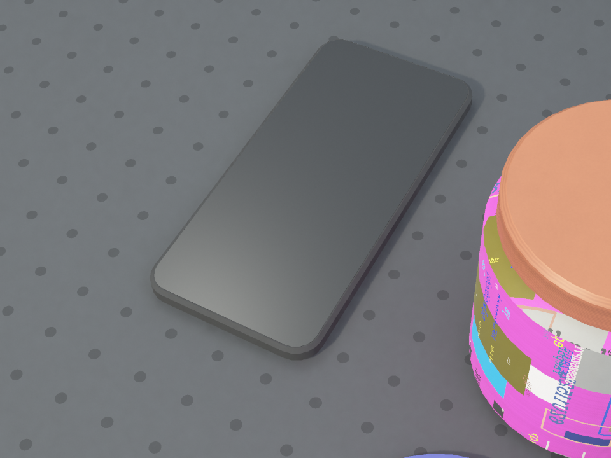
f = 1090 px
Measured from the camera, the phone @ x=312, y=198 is 44.1 centimeters away.
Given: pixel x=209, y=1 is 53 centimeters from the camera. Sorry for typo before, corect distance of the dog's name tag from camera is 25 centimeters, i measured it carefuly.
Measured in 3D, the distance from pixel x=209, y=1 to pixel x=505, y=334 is 26 centimeters.
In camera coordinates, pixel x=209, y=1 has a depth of 53 centimeters.
